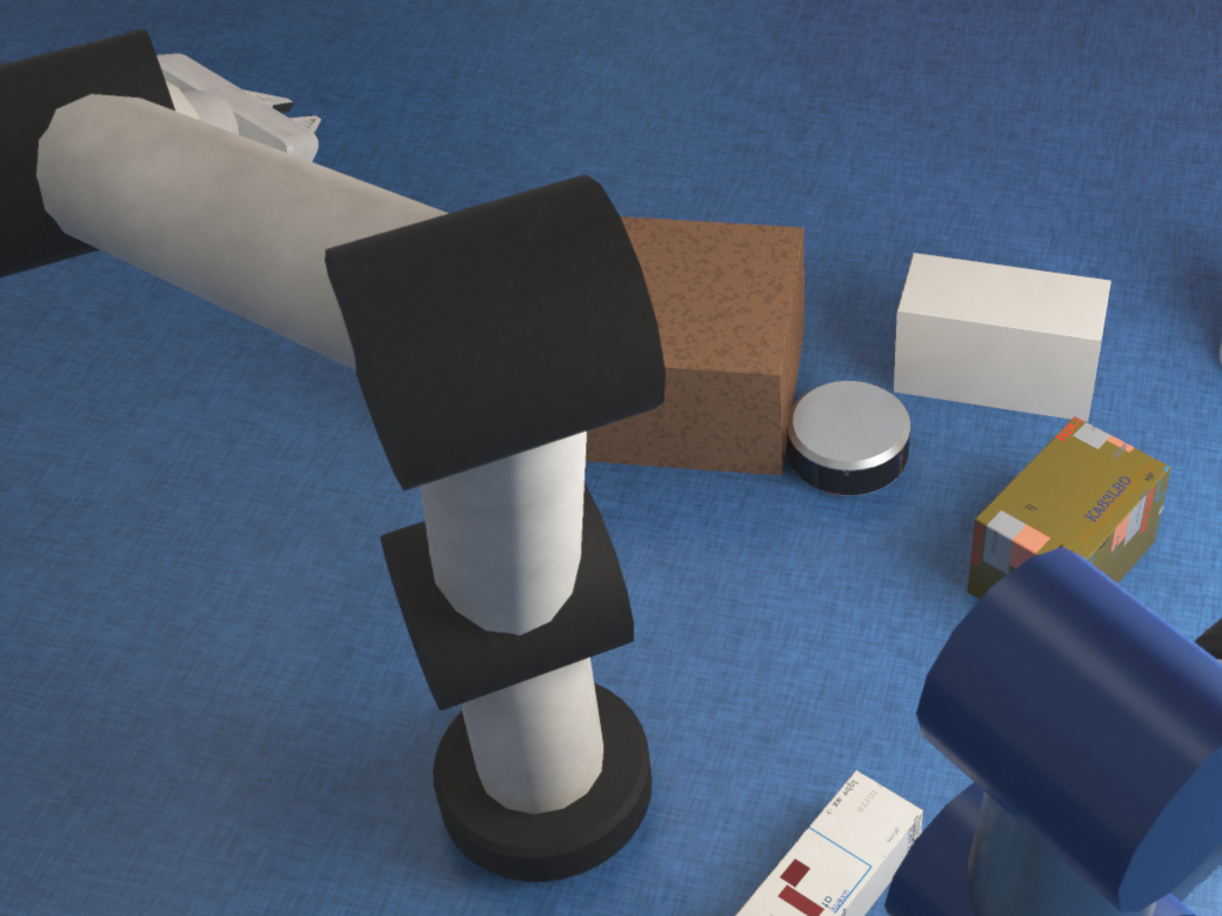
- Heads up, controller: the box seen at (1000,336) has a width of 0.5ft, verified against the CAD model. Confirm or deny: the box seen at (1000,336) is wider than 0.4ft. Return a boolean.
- True
